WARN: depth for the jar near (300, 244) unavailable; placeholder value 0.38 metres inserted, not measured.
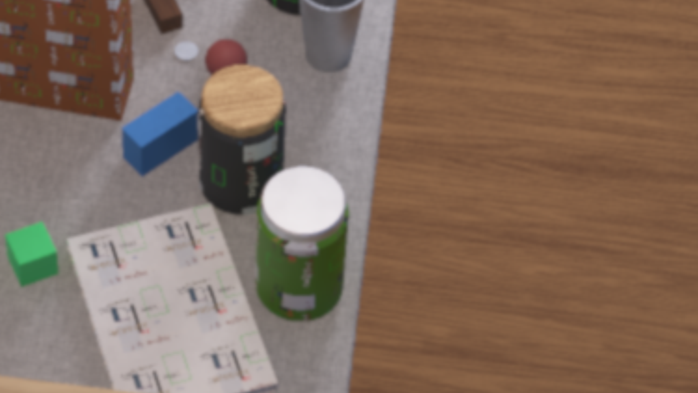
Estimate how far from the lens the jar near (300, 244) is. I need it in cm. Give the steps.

True size: about 7.8 cm
Edges: (258, 243), (345, 246)
Size in the image = sqrt((345 - 258)^2 + (246 - 243)^2) = 87 px
Focal length: about 2430 px
Depth = focal length * true size / size in the image = 2430 * 7.8 / 87 = 217.9 cm
